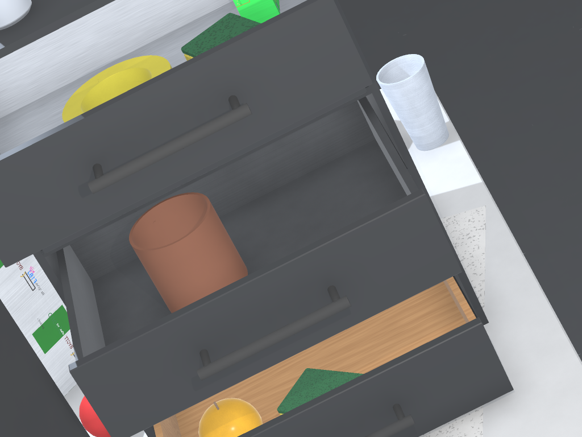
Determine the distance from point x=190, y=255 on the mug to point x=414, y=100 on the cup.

roughly 1.9 feet

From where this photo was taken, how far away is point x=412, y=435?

roughly 6 feet

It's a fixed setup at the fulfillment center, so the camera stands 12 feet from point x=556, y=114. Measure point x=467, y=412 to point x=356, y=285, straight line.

roughly 0.9 feet

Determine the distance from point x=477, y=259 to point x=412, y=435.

roughly 1 foot

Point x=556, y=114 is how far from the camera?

12 feet

